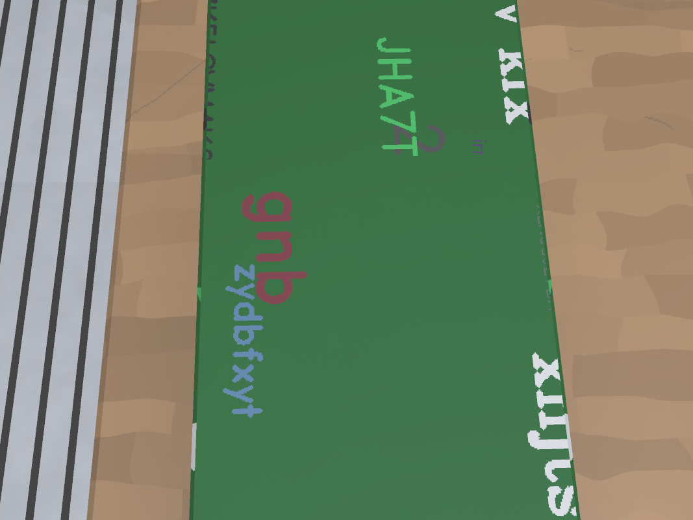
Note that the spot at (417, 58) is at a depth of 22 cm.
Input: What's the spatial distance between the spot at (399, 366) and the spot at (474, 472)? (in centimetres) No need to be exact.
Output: It comes to 3 cm.
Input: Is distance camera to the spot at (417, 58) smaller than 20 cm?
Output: Nope.
